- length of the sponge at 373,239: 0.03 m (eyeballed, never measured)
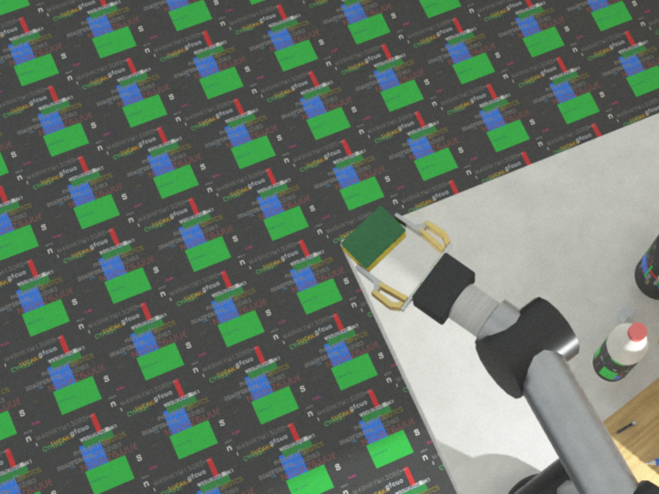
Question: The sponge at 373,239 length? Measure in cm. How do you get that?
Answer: Depth ~ 239.9 cm
Edges: (352, 259), (395, 219)
Size in pixels = sqrt((395 - 352)**2 + (259 - 219)**2) = 59 px
Focal length ~ 1550 px
Real size = depth * size in pixels / focal length = 239.9 * 59 / 1550 = 9.1 cm
